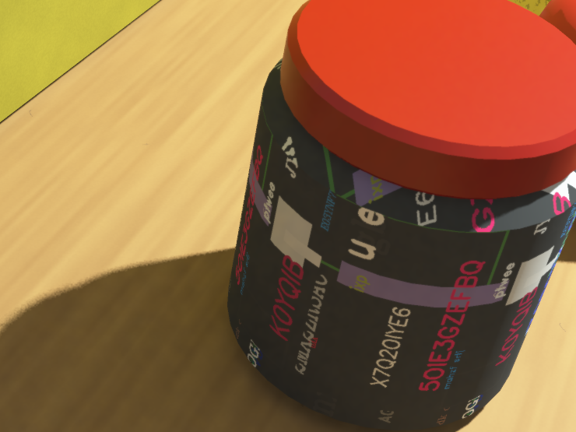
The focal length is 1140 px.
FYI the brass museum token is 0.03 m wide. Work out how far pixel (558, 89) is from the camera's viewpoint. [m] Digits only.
0.268
